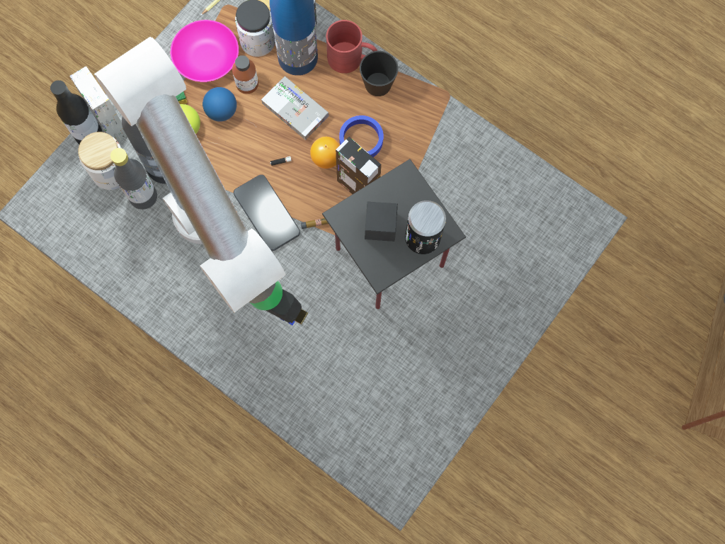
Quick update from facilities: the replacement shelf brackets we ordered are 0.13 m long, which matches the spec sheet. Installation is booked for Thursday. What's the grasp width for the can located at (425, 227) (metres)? The can located at (425, 227): about 0.06 m.
